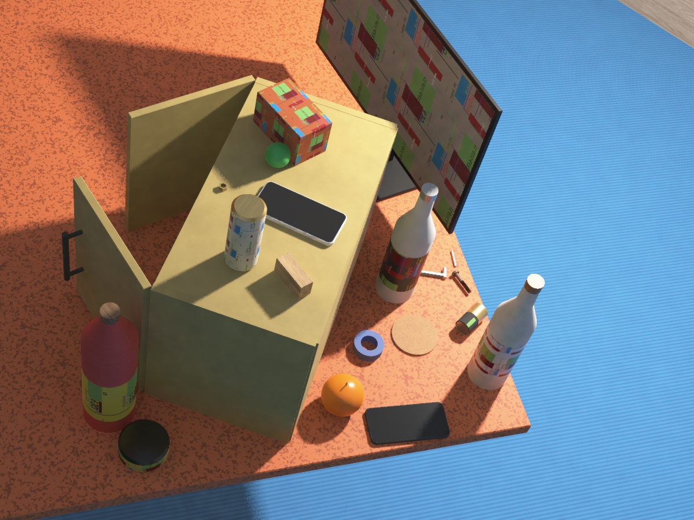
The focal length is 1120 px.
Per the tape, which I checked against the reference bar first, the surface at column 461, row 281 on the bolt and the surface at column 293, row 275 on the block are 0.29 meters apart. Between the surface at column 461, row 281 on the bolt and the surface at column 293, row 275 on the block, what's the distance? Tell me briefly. I get 0.29 meters.
